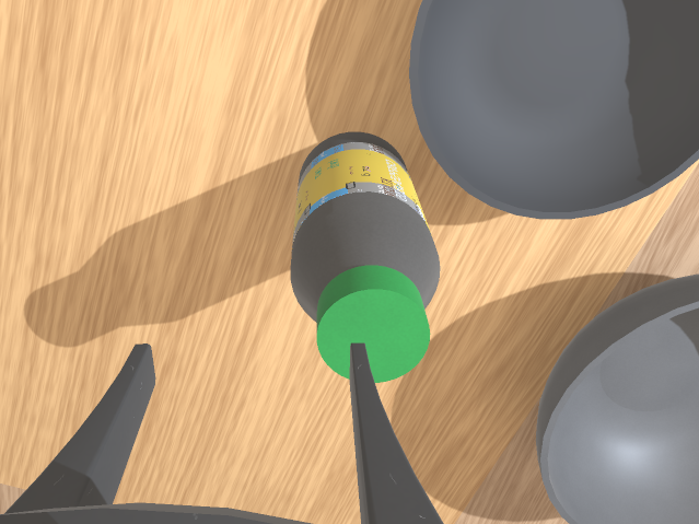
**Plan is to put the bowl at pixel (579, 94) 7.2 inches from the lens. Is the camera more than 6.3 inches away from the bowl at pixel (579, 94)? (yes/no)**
yes

